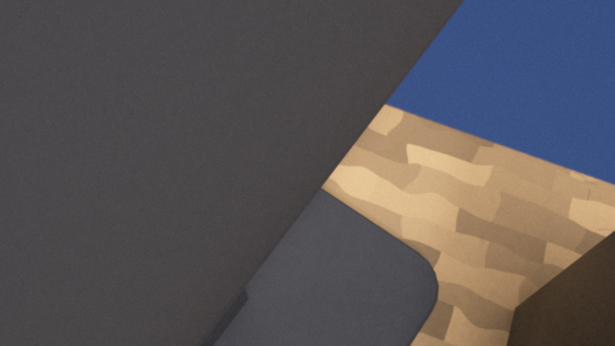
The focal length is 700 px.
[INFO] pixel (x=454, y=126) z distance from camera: 118 cm
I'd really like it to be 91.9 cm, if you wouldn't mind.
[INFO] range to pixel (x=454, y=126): 118 cm
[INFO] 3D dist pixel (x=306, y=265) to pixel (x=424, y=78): 85.4 cm
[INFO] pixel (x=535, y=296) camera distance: 37.7 cm
